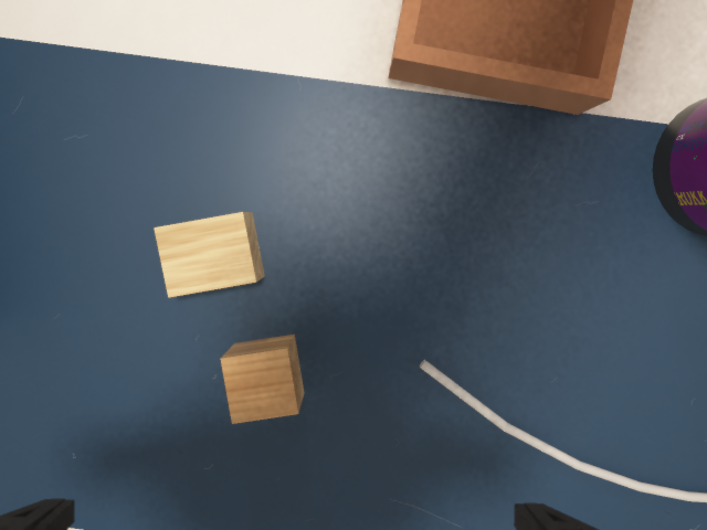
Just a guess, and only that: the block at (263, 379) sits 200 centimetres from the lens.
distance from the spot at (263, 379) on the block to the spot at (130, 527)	11.7 centimetres
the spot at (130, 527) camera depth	28.6 centimetres
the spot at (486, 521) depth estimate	28.6 centimetres
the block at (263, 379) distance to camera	24.9 centimetres
